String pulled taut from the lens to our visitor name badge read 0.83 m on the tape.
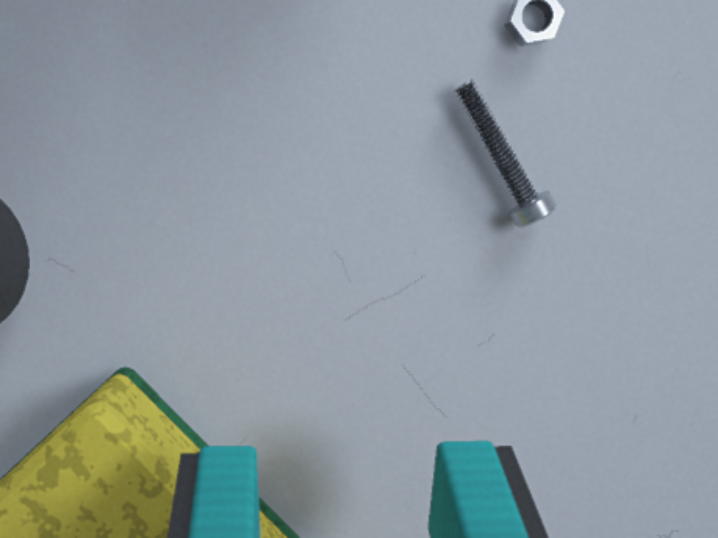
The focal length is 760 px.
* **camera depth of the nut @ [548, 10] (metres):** 0.17
